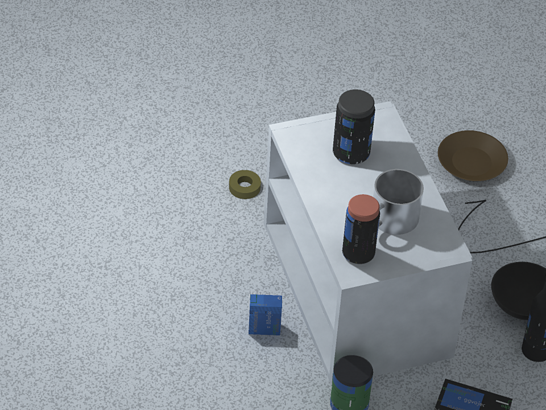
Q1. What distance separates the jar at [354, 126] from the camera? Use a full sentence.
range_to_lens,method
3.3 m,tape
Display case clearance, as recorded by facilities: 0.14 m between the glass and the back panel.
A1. The jar at [354, 126] is at a depth of 3.3 m.

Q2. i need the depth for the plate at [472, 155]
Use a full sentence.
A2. The plate at [472, 155] has a depth from the camera of 3.82 m.

